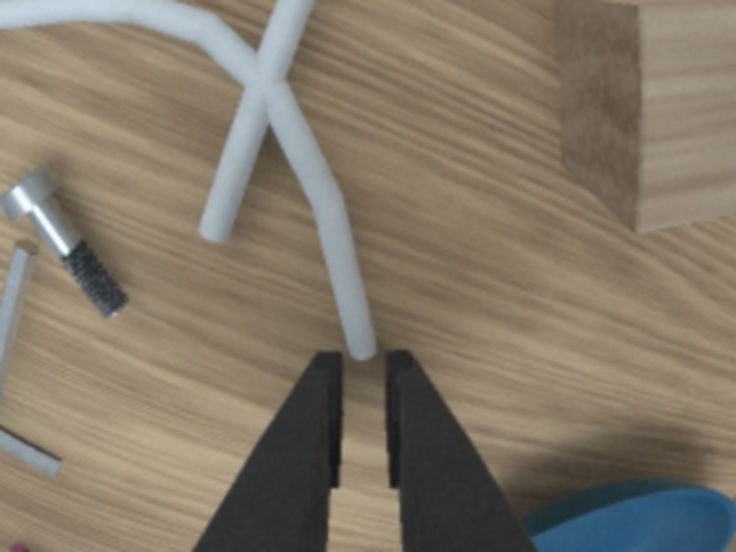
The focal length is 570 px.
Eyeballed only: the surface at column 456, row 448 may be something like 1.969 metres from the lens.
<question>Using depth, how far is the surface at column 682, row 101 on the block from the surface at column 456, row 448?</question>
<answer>About 0.067 metres, straight-line.</answer>
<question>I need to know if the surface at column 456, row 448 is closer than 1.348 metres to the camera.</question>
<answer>Yes</answer>
